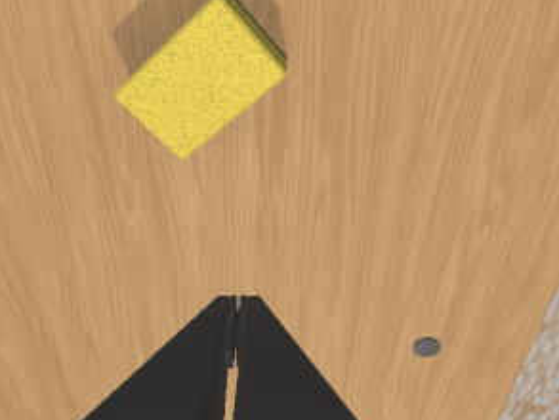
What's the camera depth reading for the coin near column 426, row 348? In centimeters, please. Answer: 42.9
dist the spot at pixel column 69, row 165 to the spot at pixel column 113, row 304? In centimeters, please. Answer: 14.6
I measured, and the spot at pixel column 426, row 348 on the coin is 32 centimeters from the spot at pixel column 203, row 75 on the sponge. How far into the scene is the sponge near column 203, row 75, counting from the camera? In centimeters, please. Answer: 24.4
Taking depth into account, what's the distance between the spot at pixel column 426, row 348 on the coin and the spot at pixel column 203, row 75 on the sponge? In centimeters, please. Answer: 32
